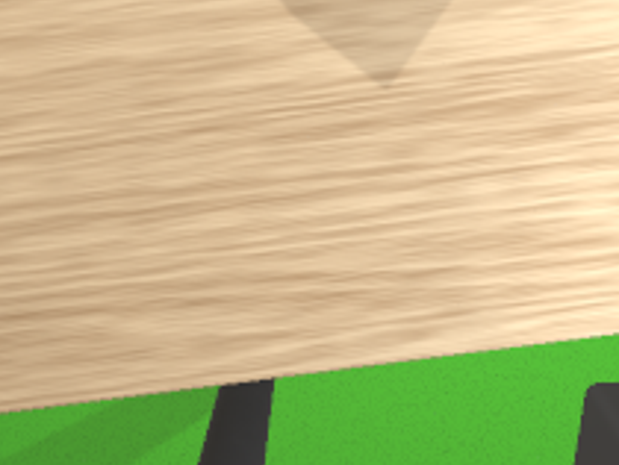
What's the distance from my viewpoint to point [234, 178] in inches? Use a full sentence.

The camera is separated from point [234, 178] by 18.6 inches.

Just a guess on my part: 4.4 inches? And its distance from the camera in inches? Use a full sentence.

Relative to the camera, point [234, 178] sits at a depth of 18.6 inches.

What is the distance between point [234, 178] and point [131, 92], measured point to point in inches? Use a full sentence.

The straight-line distance between point [234, 178] and point [131, 92] is 3 inches.

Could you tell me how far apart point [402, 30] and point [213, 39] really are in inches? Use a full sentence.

The straight-line distance between point [402, 30] and point [213, 39] is 4.3 inches.

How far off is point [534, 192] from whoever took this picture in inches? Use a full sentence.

In camera coordinates, point [534, 192] has a depth of 18.6 inches.

